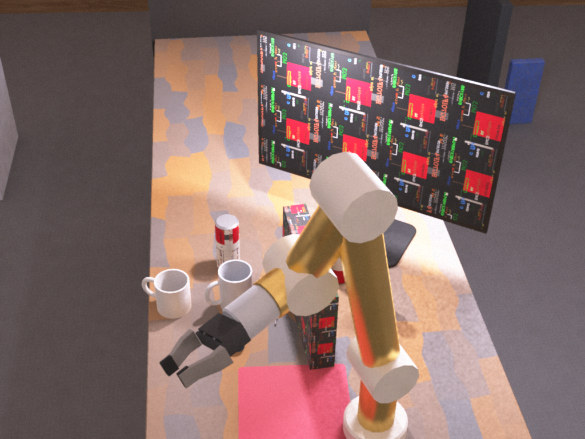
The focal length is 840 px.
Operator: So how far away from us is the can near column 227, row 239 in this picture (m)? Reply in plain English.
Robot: The z-distance from the camera to the can near column 227, row 239 is 1.85 m.
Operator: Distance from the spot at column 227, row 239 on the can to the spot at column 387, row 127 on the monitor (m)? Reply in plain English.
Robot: The distance from the spot at column 387, row 127 on the monitor to the spot at column 227, row 239 on the can is 0.43 m.
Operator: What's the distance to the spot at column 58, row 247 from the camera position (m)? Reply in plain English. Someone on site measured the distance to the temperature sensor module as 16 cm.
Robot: The depth of the spot at column 58, row 247 is 3.18 m.
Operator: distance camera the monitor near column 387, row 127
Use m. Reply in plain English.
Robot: Seen from the camera, the monitor near column 387, row 127 lies at a depth of 1.81 m.
